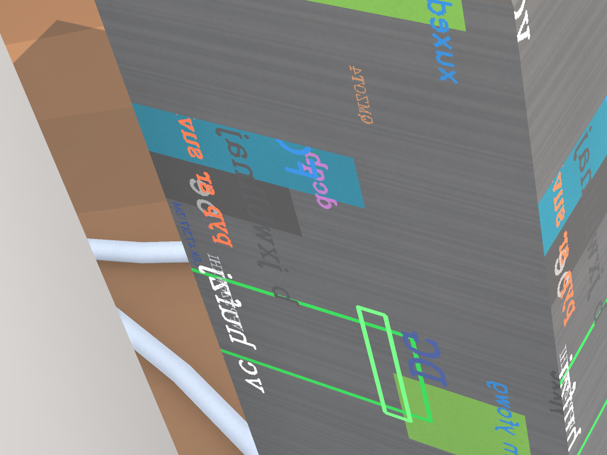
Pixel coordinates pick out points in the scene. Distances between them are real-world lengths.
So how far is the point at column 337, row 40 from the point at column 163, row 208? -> 26.6 cm
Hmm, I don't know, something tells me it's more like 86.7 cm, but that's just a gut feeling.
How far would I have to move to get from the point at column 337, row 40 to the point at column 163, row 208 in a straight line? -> 26.6 cm
